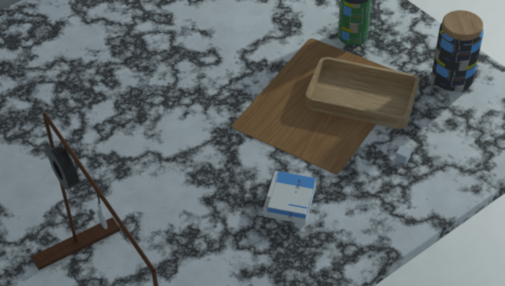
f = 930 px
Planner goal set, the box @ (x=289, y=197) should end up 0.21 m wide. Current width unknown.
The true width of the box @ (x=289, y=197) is 0.08 m.
